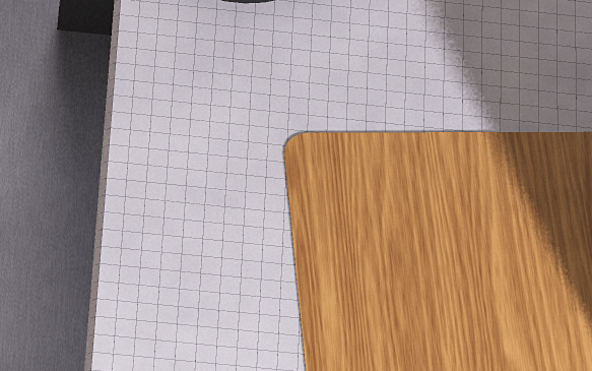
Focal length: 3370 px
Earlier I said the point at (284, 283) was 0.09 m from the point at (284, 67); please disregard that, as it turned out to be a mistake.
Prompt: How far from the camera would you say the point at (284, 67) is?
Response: Seen from the camera, the point at (284, 67) lies at a depth of 1.56 m.

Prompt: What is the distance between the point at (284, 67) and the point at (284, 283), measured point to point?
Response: Measured point to point, the point at (284, 67) and the point at (284, 283) are 0.12 m apart.

